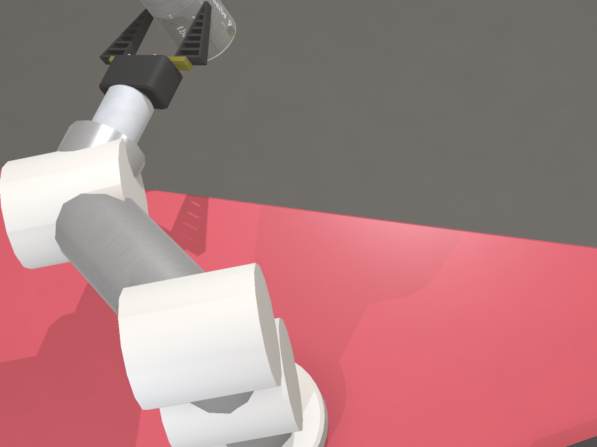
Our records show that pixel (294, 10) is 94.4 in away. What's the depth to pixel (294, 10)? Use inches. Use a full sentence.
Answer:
The z-distance from the camera to pixel (294, 10) is 94.4 in.
